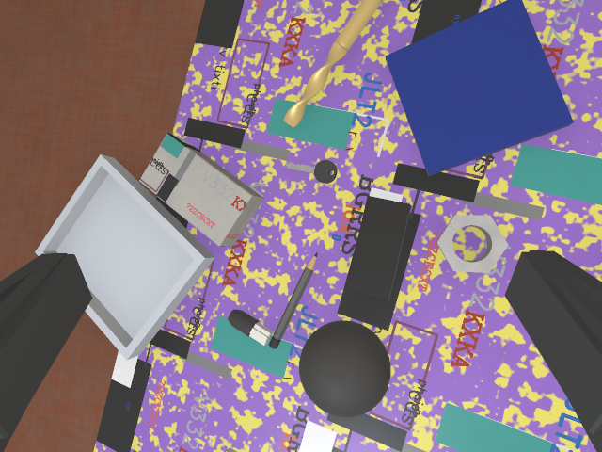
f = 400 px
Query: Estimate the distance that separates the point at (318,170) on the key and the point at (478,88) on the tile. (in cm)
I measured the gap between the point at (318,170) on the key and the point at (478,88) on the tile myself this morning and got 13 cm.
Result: 13 centimeters
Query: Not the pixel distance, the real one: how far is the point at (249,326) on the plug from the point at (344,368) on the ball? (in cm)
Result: 10 centimeters
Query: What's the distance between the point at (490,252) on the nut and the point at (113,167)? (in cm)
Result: 32.3 centimeters
